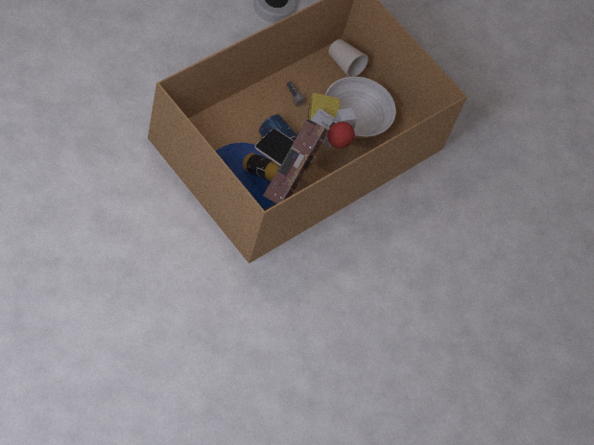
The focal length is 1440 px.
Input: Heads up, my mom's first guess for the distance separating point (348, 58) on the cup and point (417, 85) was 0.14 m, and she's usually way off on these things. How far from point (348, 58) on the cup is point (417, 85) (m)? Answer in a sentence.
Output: That's roughly 0.18 m.
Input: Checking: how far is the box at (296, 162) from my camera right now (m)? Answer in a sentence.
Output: The box at (296, 162) sits about 3.19 m away.
